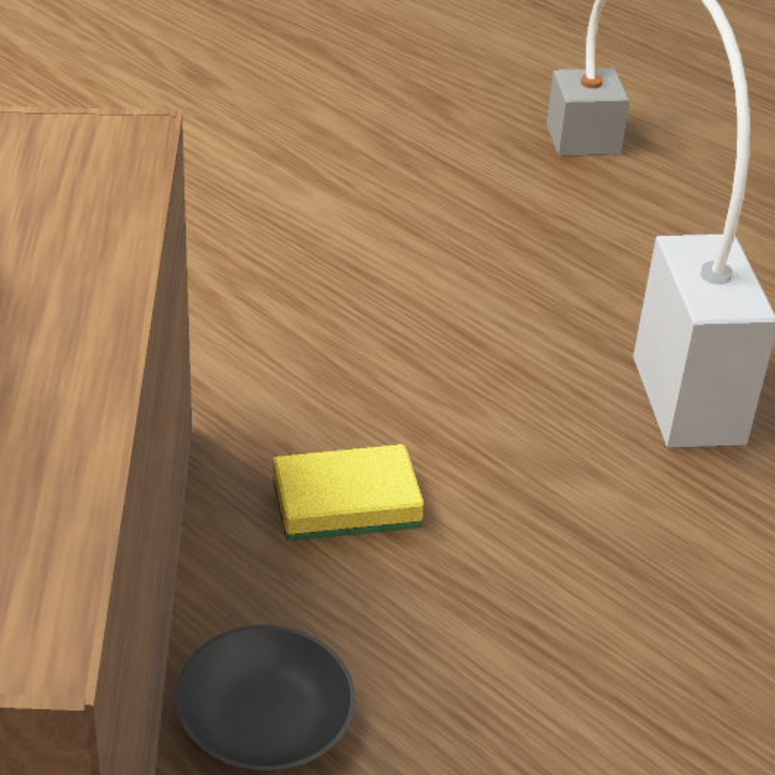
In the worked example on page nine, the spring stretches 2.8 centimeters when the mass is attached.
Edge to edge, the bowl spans 11 centimeters.
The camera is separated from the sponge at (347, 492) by 109 centimeters.
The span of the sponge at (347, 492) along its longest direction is 10 centimeters.
